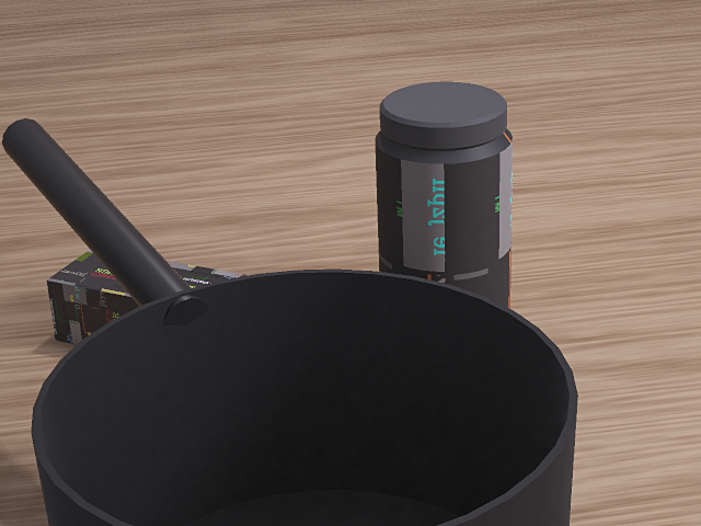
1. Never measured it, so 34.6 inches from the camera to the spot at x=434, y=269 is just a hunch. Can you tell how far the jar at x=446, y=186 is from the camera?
28.2 inches.
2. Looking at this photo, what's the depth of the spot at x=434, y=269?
29 inches.
